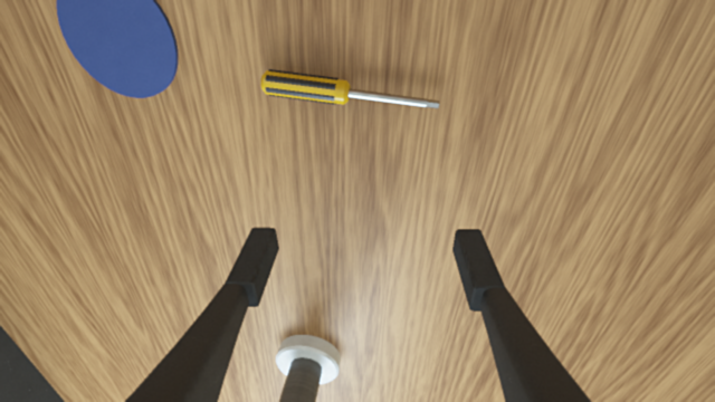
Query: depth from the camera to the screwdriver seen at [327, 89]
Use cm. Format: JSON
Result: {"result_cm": 27}
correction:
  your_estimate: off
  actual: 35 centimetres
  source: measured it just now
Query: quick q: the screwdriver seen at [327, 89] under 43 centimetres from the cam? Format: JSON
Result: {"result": true}
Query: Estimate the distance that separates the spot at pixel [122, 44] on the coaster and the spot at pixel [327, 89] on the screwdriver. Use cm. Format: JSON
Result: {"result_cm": 23}
